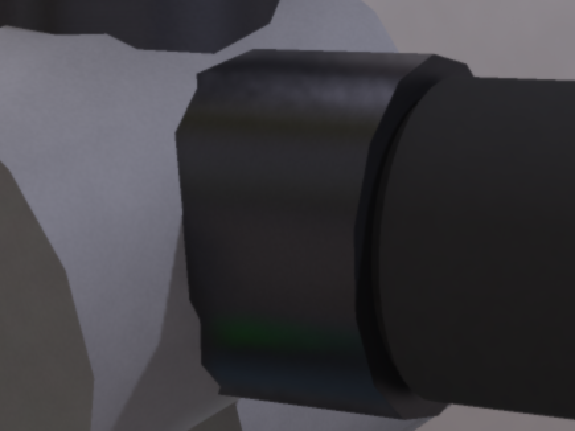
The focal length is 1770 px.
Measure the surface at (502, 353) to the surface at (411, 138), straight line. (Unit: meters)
about 0.04 metres
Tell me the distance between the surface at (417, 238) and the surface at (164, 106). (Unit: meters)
about 0.056 metres
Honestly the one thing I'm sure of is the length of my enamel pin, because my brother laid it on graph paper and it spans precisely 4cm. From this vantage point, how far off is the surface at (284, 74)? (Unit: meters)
about 0.325 metres
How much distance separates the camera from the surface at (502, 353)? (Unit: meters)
about 0.298 metres
